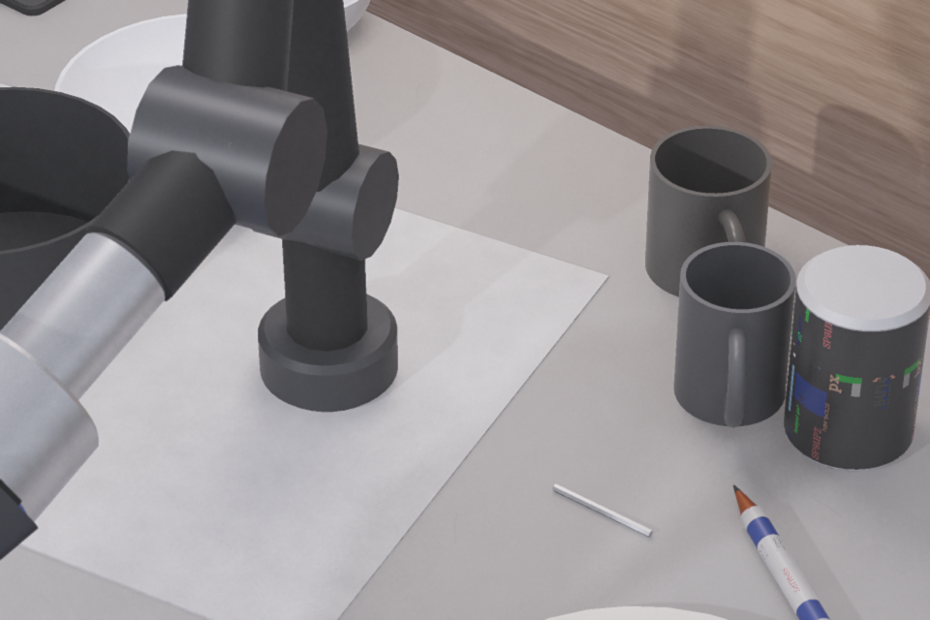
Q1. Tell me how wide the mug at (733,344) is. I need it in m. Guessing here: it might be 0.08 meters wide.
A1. I'd put it at 0.06 meters.

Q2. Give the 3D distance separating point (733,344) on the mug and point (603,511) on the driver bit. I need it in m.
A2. Approximately 0.12 meters.

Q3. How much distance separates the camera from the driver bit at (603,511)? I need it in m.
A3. 1.49 meters or so.

